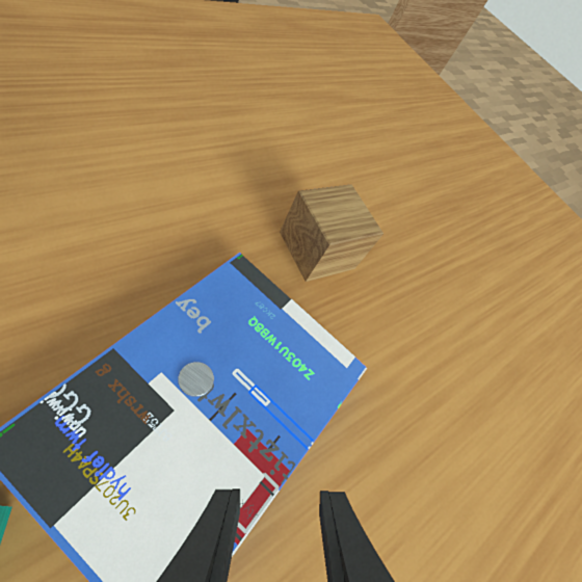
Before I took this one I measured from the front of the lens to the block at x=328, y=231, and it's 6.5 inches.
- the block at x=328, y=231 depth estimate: 6.5 inches
